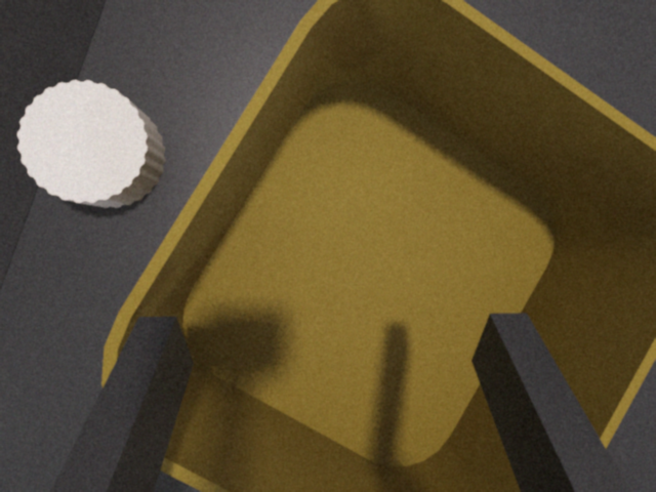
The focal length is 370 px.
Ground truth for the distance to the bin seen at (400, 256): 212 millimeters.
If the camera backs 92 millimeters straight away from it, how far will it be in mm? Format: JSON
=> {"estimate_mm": 304}
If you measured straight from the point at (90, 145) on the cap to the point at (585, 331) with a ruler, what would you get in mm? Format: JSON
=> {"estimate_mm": 244}
